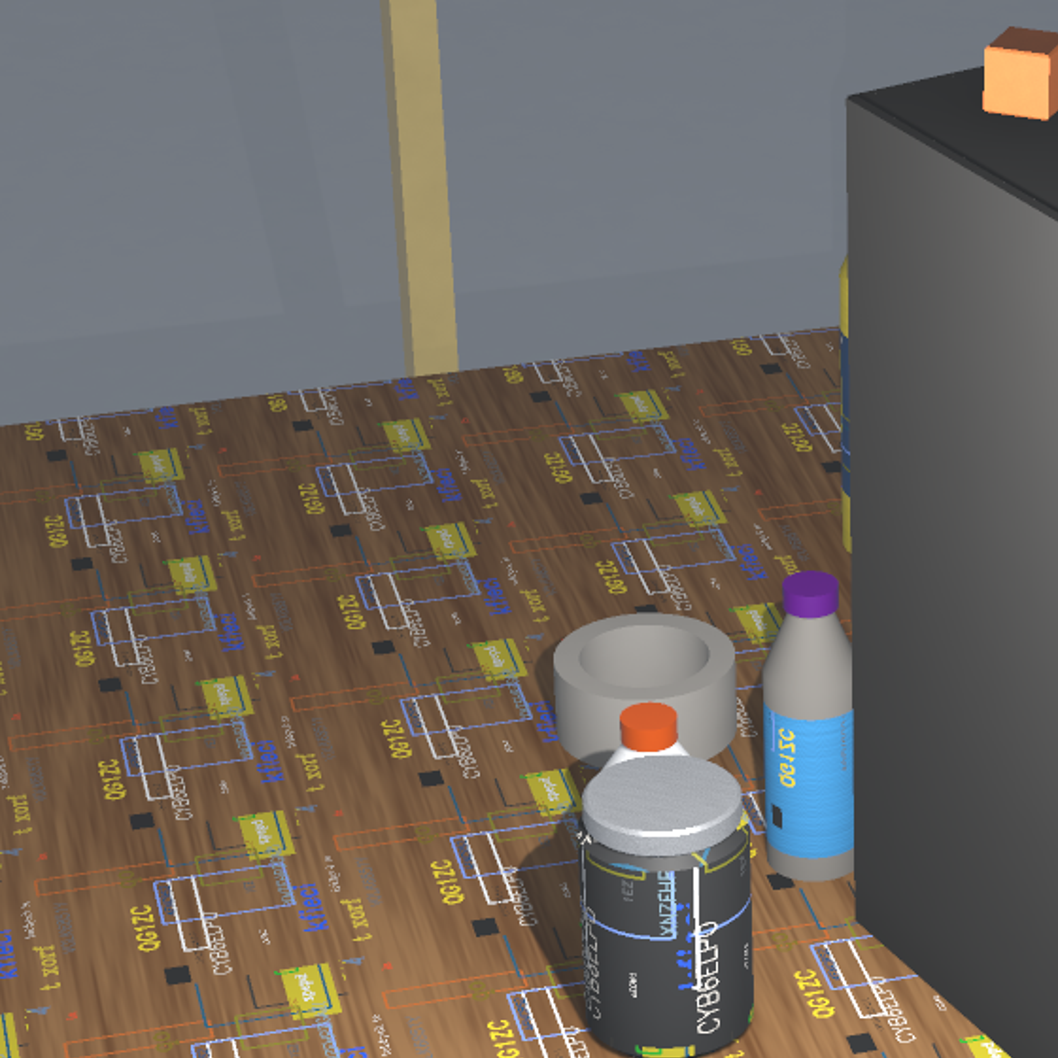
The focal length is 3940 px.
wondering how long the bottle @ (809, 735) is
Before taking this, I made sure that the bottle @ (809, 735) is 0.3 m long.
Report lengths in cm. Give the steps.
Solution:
Real span ≈ 30.0 cm (your figure)
Answer: 30.0 cm
